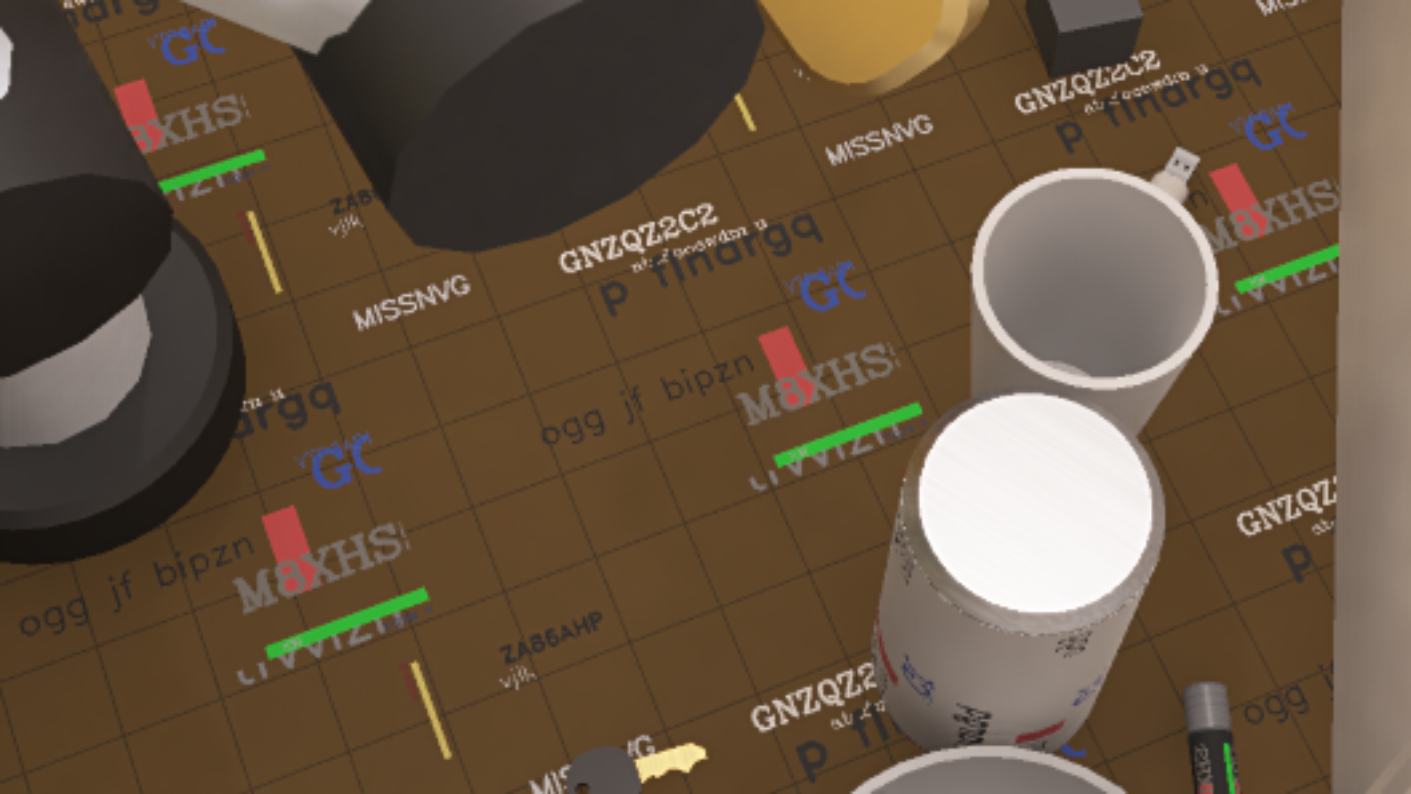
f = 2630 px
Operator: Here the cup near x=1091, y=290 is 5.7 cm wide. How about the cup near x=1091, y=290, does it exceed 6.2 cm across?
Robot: No.
